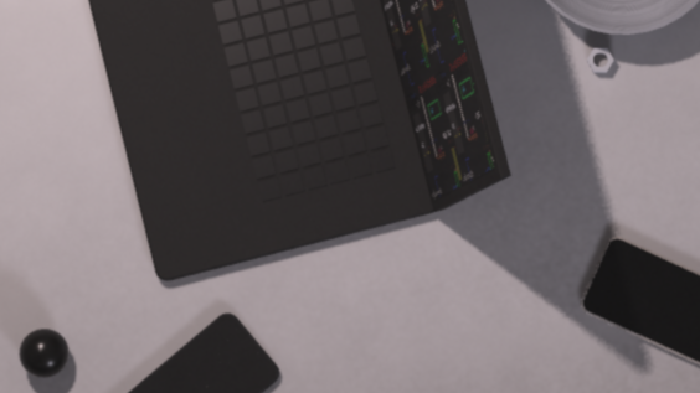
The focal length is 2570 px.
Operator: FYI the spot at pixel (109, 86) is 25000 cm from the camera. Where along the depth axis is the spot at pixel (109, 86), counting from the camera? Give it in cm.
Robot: It looks closer to 212 cm, so I'd double-check that 25000 cm.
